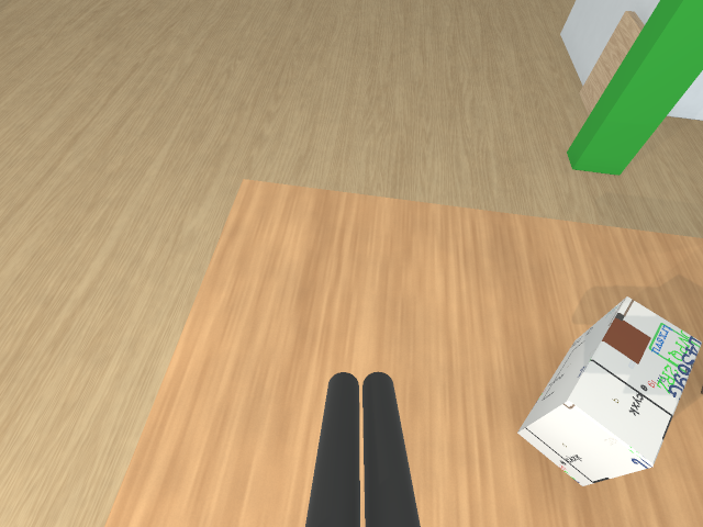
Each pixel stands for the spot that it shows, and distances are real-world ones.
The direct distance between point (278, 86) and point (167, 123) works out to 53.7 cm.
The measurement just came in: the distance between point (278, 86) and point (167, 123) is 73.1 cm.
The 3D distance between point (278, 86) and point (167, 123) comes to 73.1 cm.
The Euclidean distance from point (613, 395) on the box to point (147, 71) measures 302.6 cm.
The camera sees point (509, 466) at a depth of 29.4 cm.
